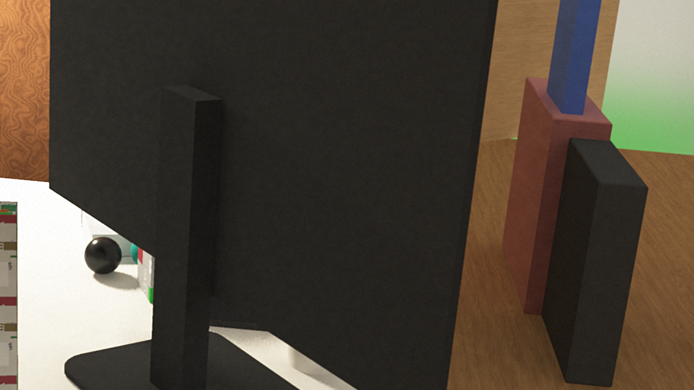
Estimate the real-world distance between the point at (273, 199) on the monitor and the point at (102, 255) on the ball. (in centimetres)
Going straight from the point at (273, 199) on the monitor to the point at (102, 255) on the ball covers 44.3 centimetres.
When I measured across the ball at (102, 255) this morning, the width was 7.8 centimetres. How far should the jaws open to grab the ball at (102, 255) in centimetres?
The ball at (102, 255) has a width of 7.8 centimetres.
